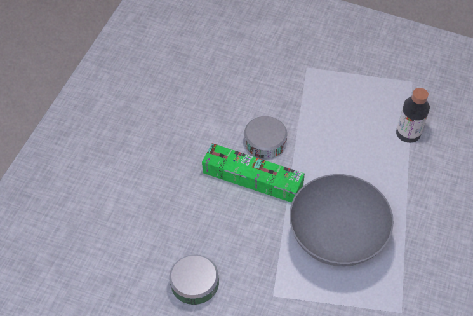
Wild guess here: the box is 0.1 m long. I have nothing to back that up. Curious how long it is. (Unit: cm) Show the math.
Distance ≈ 132.8 cm
Edges: (204, 156), (300, 188)
Apparent size = √((300 - 204)² + (188 - 156)²) = 101 px
Focal length ≈ 700 px
Actual size = distance × apparent size / focal length = 132.8 × 101 / 700 = 19.2 cm
